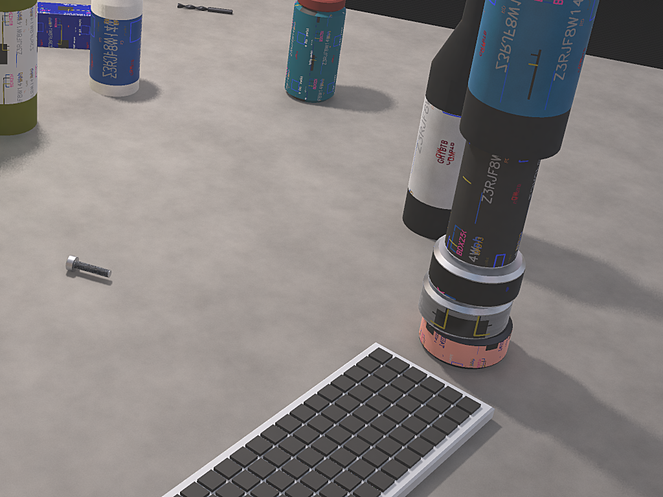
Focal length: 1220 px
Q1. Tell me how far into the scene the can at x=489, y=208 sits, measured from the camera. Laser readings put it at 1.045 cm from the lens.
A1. I think there's been a mix-up: it looks like 1.045 m, not 1.045 cm.

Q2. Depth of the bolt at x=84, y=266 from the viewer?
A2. approx. 1.173 m

